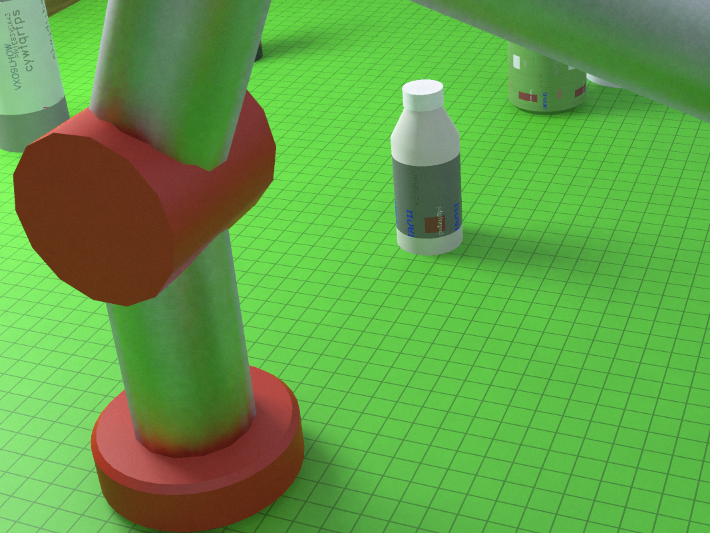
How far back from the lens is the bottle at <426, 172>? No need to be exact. Estimated at 83 cm.
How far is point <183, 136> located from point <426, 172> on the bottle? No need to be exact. Roughly 34 cm in a straight line.
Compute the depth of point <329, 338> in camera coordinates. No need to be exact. 78 cm or so.
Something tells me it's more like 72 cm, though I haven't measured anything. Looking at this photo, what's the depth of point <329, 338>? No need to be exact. Depth: 78 cm.
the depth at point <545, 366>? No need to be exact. 73 cm from the camera.
